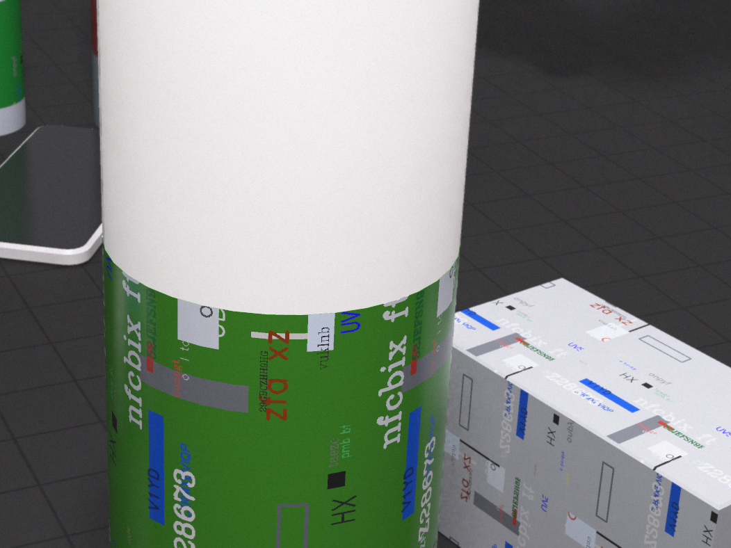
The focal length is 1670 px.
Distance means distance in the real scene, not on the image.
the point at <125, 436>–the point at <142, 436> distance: 9 mm
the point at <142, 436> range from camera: 403 mm
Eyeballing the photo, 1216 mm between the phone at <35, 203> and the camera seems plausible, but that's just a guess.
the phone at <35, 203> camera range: 784 mm
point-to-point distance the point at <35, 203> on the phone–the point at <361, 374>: 430 mm
